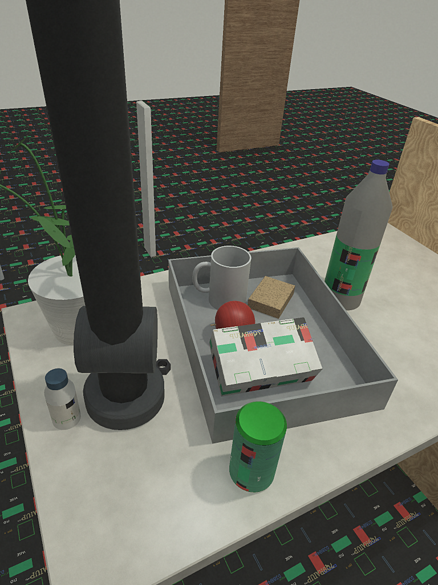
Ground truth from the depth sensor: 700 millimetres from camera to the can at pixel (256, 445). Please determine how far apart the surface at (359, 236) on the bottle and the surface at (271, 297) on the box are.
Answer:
about 283 millimetres
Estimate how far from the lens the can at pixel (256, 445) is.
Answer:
700 millimetres
